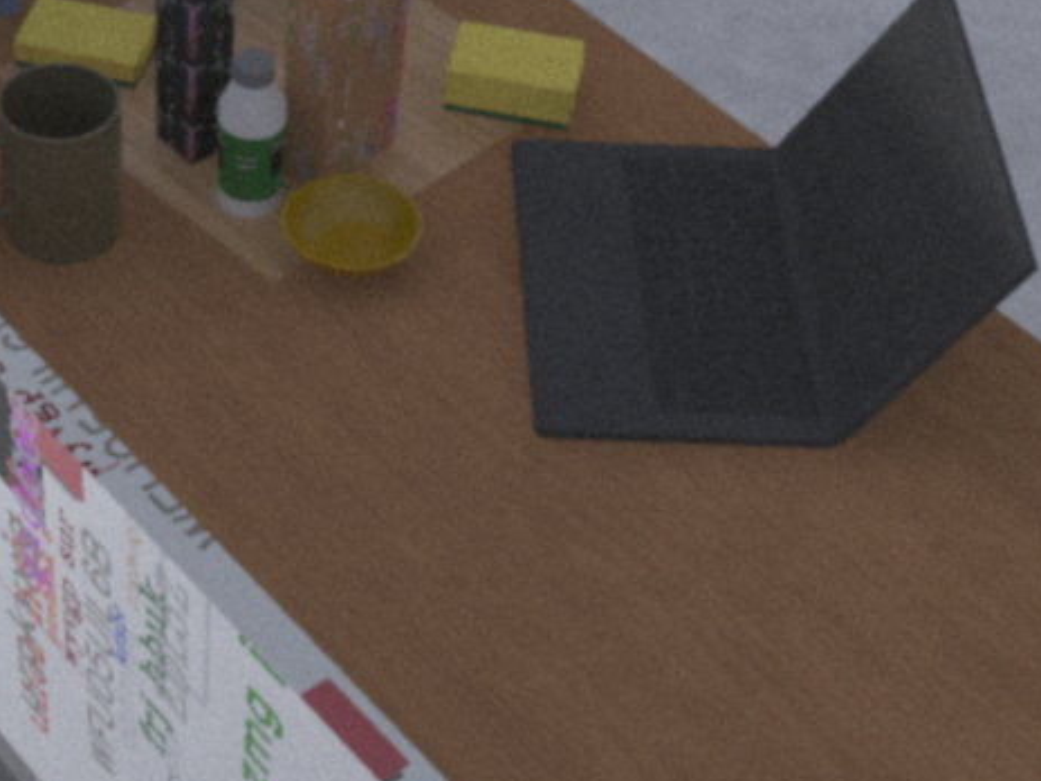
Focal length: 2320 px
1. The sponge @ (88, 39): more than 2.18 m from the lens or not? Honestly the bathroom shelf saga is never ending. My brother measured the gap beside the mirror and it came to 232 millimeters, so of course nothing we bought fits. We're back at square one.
No.
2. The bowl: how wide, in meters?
Approximately 0.1 m.
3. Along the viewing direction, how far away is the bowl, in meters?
Approximately 1.7 m.
